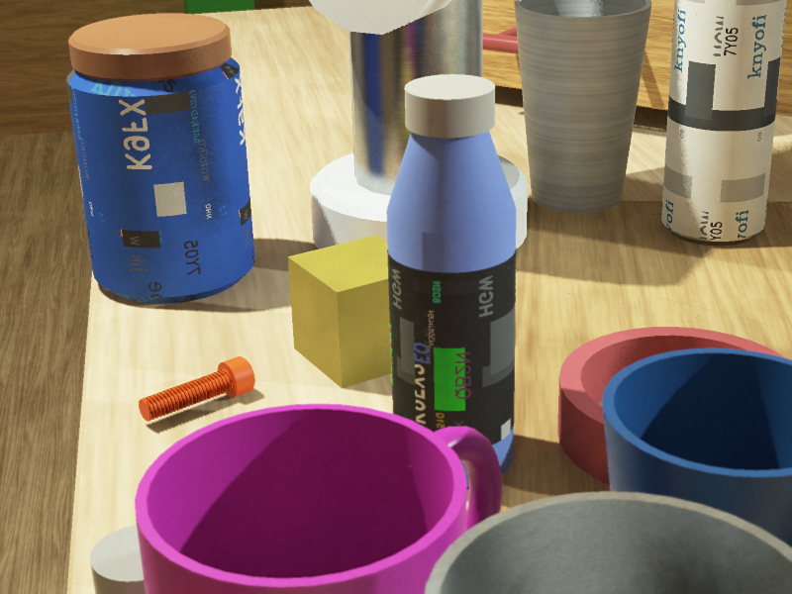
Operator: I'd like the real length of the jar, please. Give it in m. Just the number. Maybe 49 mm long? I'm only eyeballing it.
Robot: 0.14
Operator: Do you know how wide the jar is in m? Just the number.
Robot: 0.079
